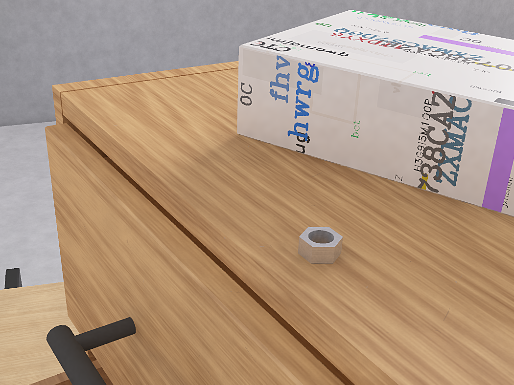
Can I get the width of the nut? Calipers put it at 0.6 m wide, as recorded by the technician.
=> About 0.6 inches, going by the photo. Is 0.6 m a typo?
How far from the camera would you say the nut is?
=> 8.5 inches
